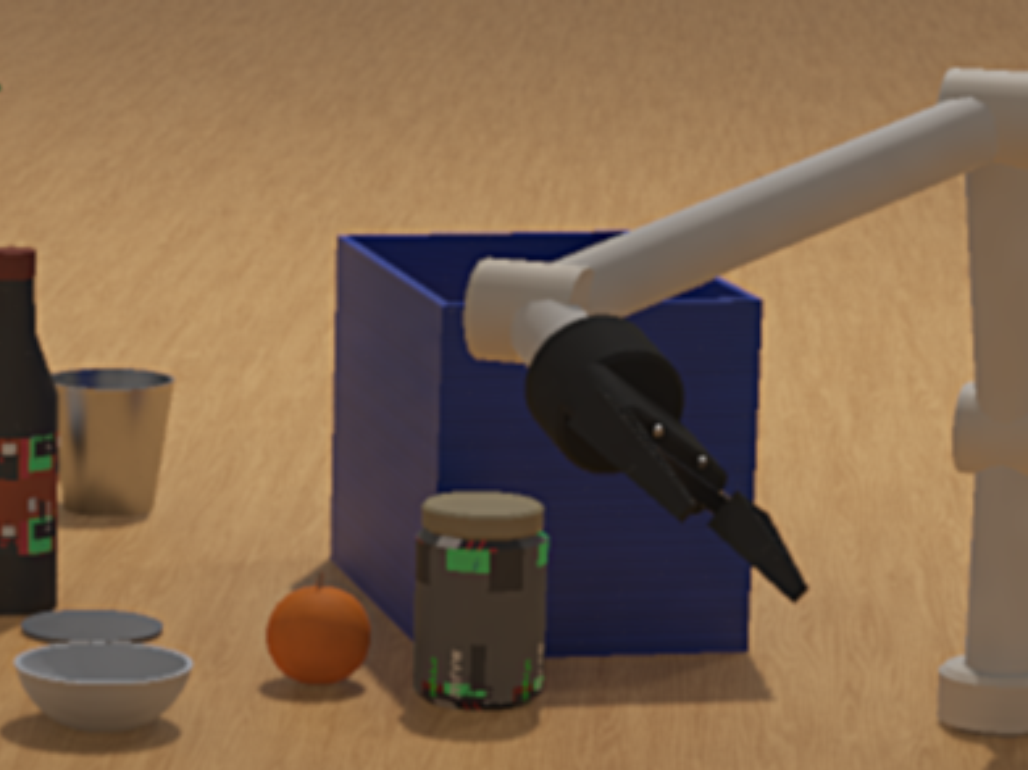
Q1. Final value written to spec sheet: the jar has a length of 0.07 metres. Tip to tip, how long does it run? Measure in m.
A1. 0.07 metres.

